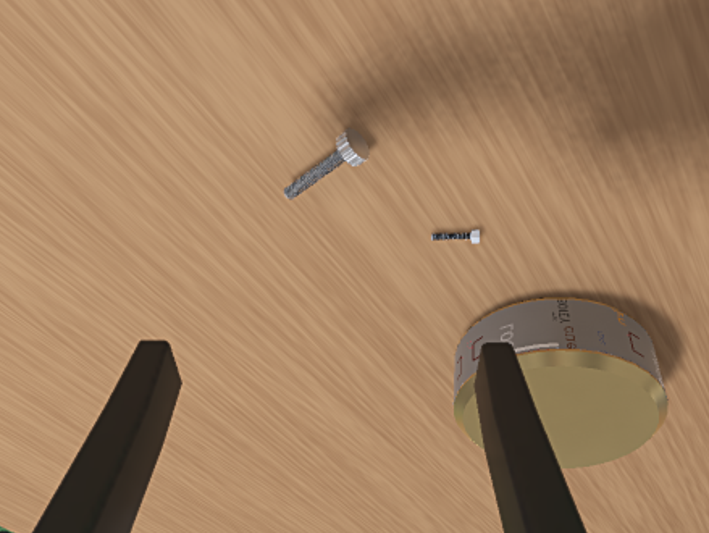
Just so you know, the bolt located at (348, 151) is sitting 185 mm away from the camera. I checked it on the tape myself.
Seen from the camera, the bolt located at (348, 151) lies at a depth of 185 mm.
